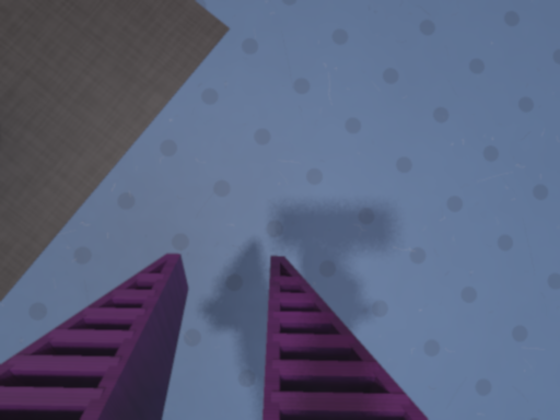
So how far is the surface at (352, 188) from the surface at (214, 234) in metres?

Just about 0.095 m.

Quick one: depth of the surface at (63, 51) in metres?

Maybe 0.21 m.

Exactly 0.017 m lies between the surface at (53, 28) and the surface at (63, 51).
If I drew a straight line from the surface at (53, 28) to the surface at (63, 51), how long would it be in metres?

The answer is 0.017 m.

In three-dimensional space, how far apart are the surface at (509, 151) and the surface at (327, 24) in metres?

0.155 m

